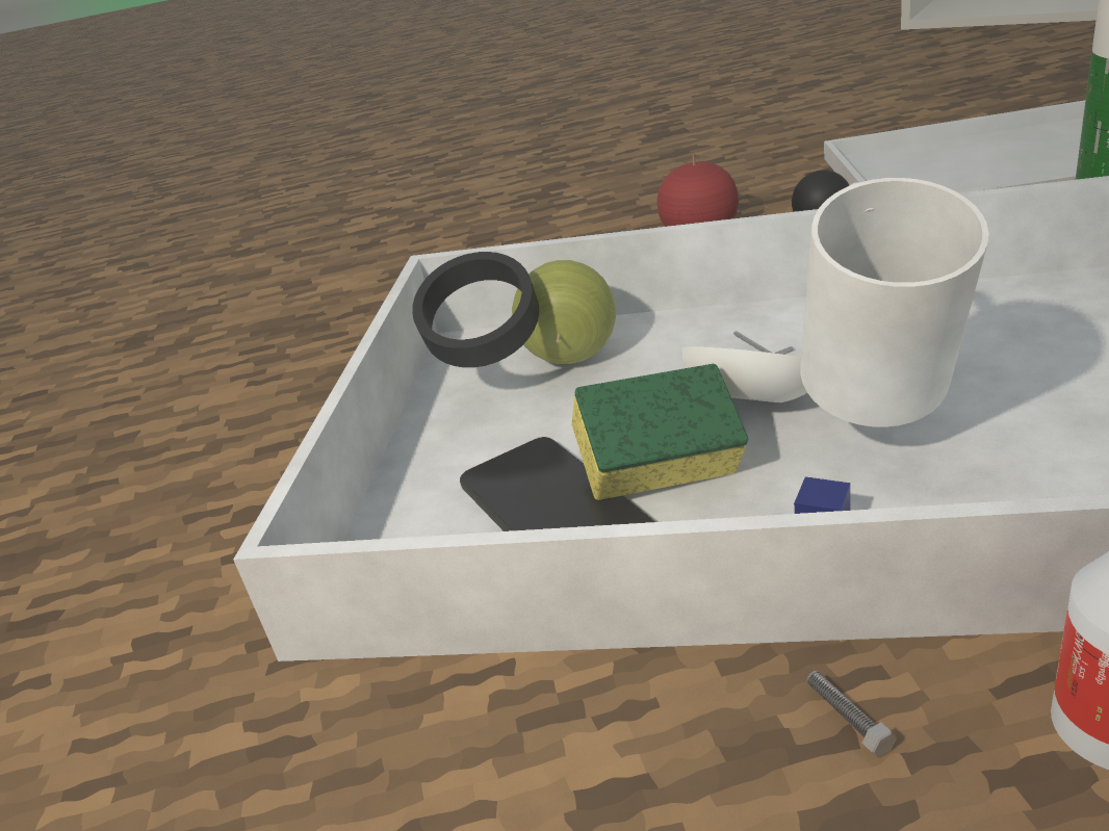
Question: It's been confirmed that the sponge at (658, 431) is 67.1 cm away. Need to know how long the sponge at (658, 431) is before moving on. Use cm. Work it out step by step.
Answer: Depth = 67.1 cm, as given
Edges: (579, 445), (738, 414)
Apparent size = √((738 − 579)² + (445 − 414)²) = 162 px
Focal length ≈ 950 px
Actual size = depth × apparent size ÷ focal length = 67.1 × 162 ÷ 950 = 11.4 cm
